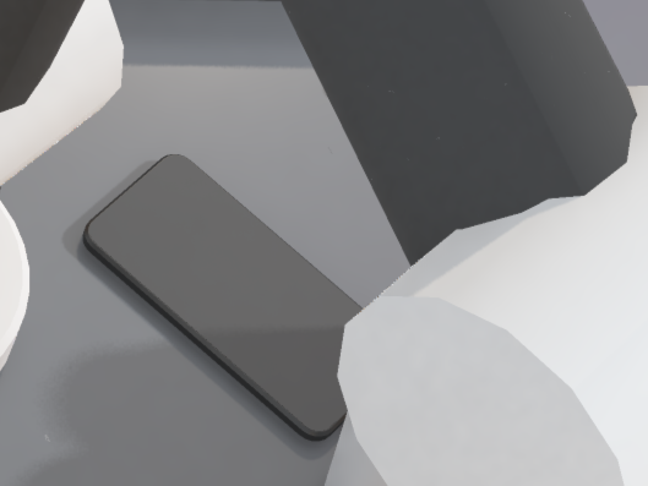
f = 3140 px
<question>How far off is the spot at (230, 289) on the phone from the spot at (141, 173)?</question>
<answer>roughly 79mm</answer>
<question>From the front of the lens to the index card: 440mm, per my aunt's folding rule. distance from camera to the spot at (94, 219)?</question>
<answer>roughly 1507mm</answer>
